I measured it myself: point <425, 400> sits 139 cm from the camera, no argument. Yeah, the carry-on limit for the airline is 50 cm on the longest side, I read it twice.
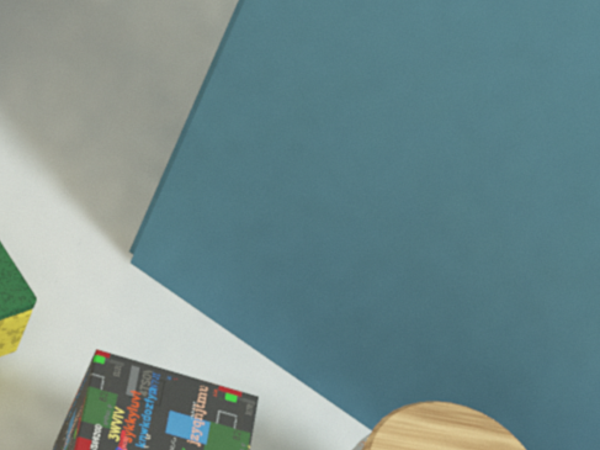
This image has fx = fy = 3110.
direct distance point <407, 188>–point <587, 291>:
9 cm
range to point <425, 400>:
139 cm
